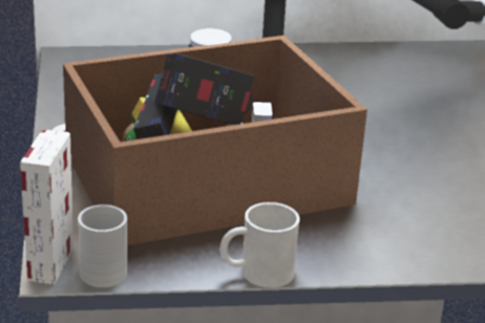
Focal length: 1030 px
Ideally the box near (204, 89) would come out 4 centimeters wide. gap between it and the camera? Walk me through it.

True size ≈ 8.1 cm
Edges: (197, 115), (211, 63)
Apparent size = √((211 - 197)² + (115 - 63)²) = 54 px
Depth = focal length × true size / apparent size = 1030 × 8.1 / 54 = 154.5 cm
